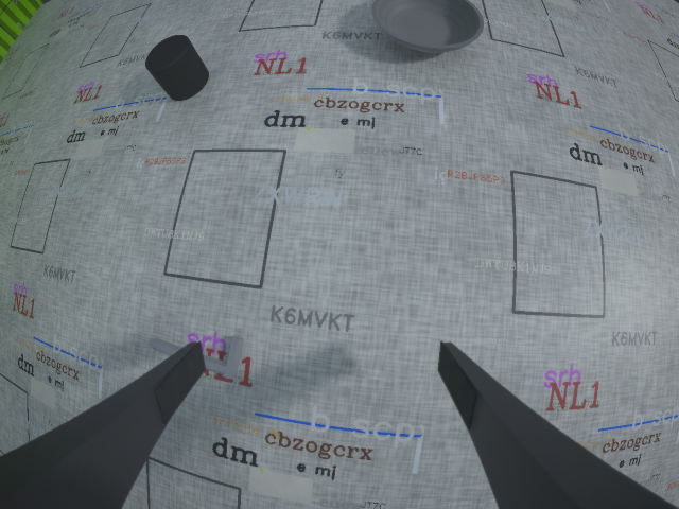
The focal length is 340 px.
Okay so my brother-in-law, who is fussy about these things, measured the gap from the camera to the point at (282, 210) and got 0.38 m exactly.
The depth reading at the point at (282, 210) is 0.38 m.
